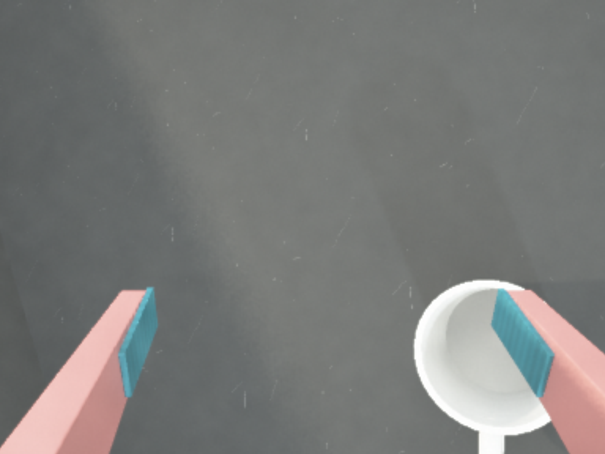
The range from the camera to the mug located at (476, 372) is 32.7 centimeters.
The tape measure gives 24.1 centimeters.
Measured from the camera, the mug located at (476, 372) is 24.1 centimeters away.
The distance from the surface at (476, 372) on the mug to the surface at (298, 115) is 17 centimeters.
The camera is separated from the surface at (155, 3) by 35.7 centimeters.
